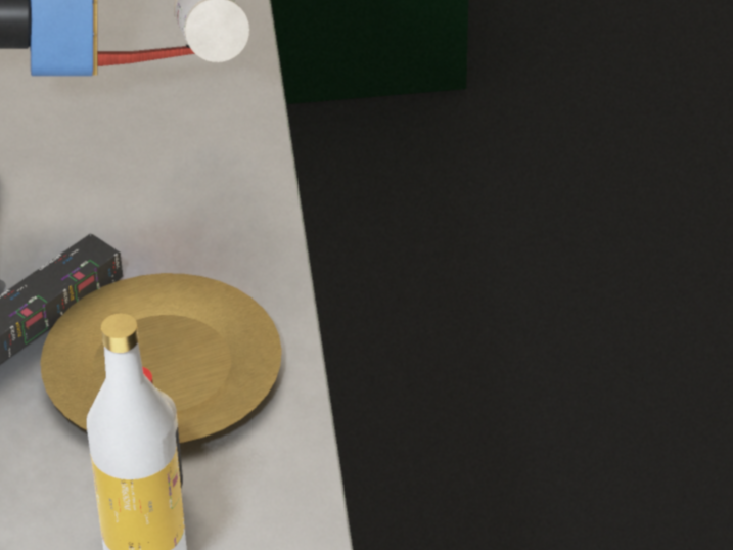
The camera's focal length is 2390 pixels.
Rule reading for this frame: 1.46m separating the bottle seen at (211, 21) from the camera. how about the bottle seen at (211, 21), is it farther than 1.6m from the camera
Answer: nope
